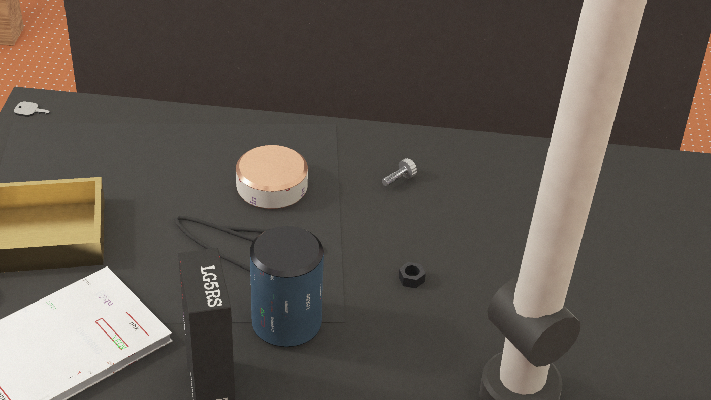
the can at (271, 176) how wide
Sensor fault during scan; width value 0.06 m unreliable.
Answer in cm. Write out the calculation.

Distance: about 142.5 cm
Edge pixels: (236, 177), (307, 177)
Size in the image = 307 - 236 = 71 px
Focal length: about 1220 px
Physical size = distance * size in the image / focal length = 142.5 * 71 / 1220 = 8.3 cm
